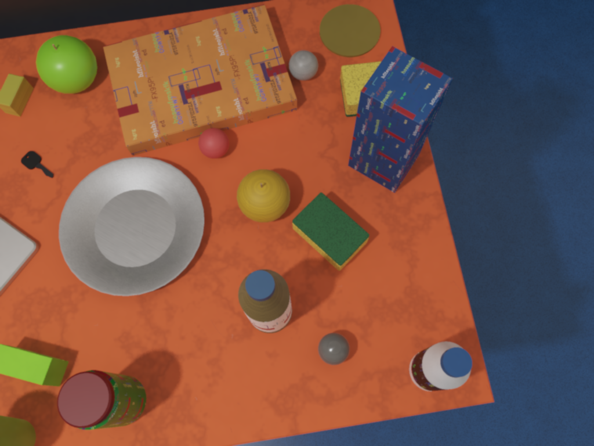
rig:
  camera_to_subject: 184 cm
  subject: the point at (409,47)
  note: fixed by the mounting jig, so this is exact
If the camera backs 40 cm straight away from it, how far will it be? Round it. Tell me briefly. It works out to 224 cm.
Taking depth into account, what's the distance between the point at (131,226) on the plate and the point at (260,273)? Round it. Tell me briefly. Straight line: 28 cm.
